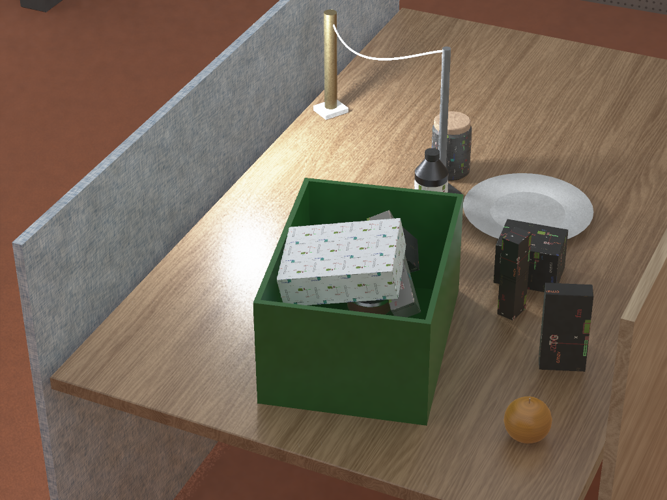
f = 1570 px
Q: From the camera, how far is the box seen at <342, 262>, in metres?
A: Maybe 2.69 m.
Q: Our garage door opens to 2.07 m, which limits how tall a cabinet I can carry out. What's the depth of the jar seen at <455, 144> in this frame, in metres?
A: 3.28 m, roughly.
